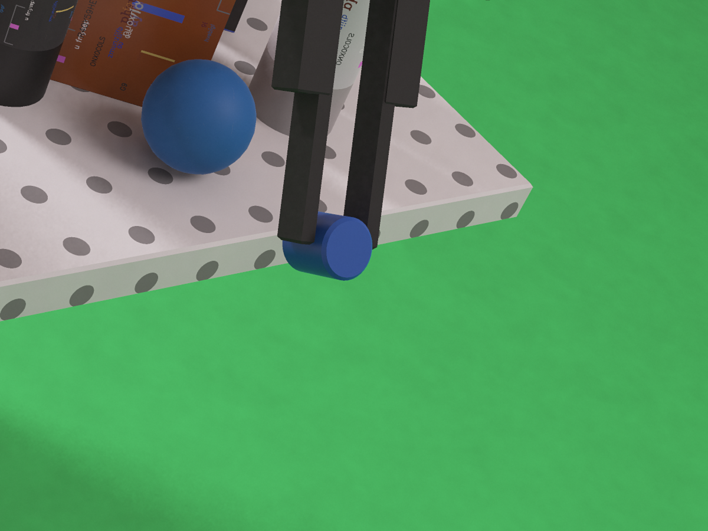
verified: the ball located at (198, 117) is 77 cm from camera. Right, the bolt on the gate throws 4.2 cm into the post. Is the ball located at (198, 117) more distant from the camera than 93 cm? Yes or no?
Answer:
no
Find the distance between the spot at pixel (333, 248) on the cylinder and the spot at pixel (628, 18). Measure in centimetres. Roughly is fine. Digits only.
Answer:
215
